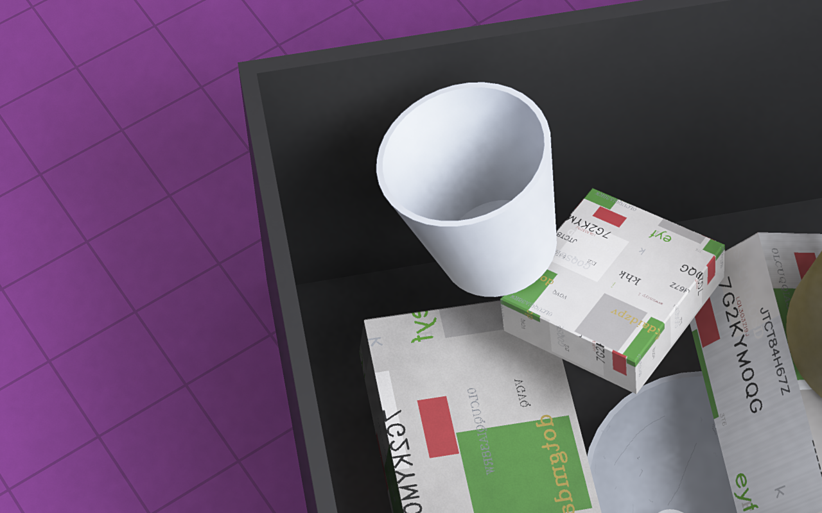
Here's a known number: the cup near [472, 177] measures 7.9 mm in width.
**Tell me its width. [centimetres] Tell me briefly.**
It looks closer to 7.9 cm, so I'd double-check that 7.9 mm.

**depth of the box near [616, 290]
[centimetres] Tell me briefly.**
That's 92.8 cm.

